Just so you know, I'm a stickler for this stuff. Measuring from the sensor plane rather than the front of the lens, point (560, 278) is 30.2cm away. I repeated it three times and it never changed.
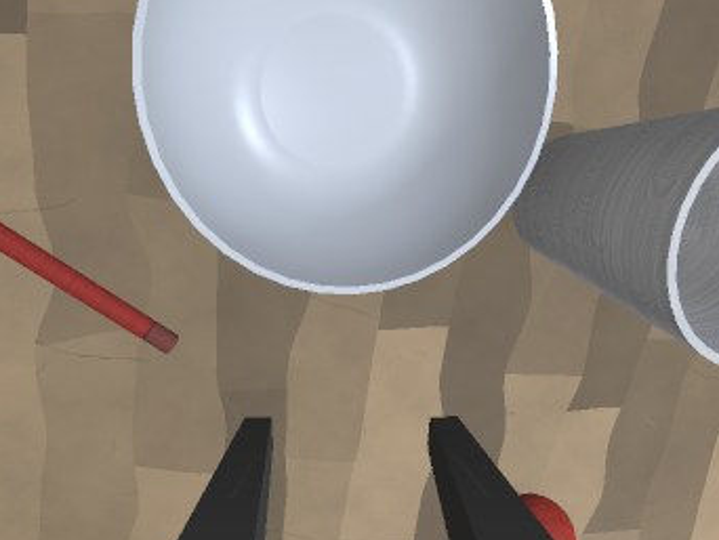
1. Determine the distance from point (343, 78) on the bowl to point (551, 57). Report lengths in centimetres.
8.2cm
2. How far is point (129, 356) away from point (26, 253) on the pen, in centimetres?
6.3cm
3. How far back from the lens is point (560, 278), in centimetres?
30.2cm
